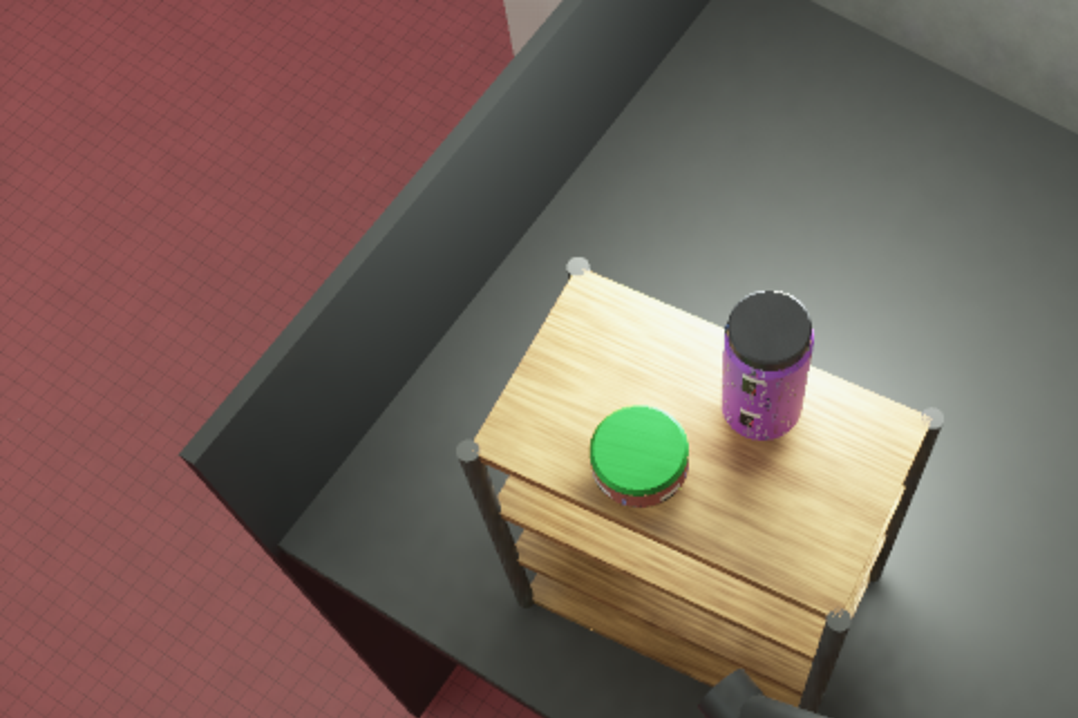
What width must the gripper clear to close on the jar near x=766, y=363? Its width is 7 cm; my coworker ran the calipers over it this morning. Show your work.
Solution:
Actual span ≈ 7.0 cm (your figure)
So the width is 7.0 cm.
